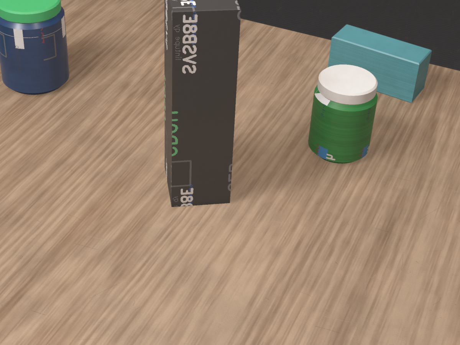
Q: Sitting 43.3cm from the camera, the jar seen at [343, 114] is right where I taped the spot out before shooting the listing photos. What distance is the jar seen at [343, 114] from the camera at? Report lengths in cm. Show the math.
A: Depth = 43.3 cm, as given
So the depth is 43.3 cm.
